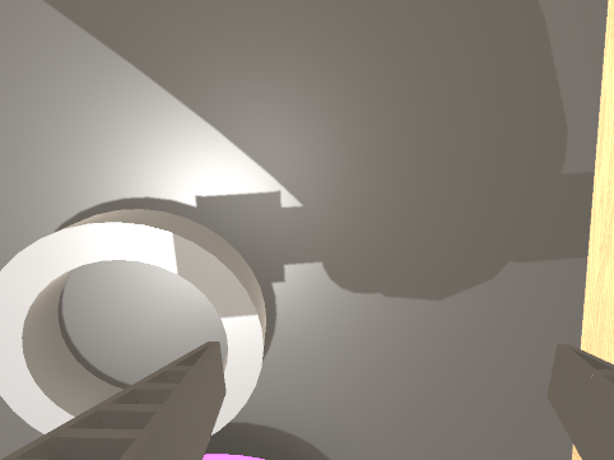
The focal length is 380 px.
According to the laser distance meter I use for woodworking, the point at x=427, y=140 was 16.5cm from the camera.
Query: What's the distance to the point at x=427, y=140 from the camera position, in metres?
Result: 0.165 m.
